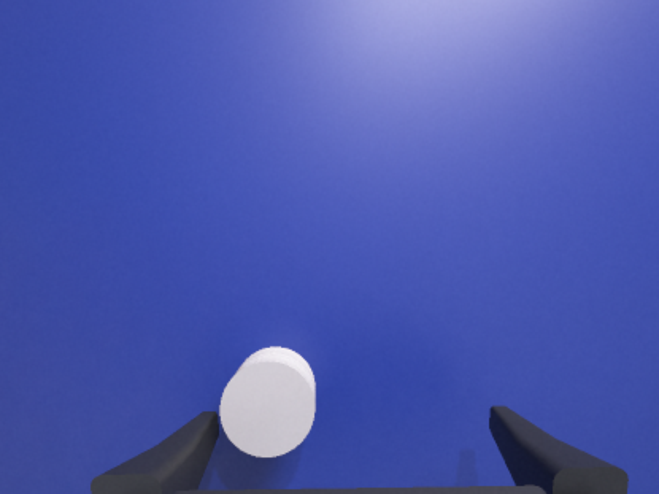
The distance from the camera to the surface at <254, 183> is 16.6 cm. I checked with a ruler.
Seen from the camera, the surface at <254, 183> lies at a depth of 16.6 cm.
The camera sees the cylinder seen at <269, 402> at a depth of 13.9 cm.
